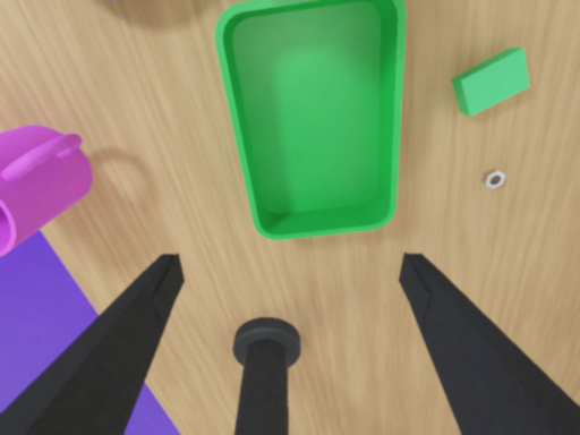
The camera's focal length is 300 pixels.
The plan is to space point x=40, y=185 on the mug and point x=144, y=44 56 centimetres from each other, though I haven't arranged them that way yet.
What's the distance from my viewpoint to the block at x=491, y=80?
The block at x=491, y=80 is at a depth of 24 centimetres.

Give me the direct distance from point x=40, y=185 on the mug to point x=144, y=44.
The 3D distance between point x=40, y=185 on the mug and point x=144, y=44 comes to 14 centimetres.

